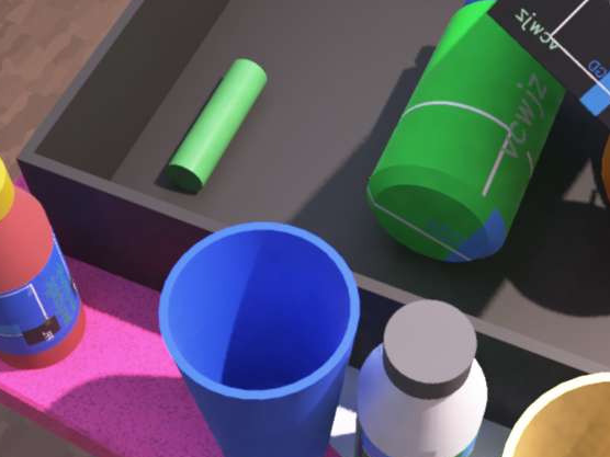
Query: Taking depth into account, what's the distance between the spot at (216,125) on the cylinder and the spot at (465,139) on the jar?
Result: about 13.1 cm
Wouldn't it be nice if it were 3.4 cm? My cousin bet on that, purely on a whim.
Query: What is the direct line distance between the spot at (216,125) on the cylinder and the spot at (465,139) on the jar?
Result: about 13.1 cm
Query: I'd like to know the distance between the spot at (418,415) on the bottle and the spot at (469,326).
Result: about 3.5 cm
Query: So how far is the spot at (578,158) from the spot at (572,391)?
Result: about 19.6 cm
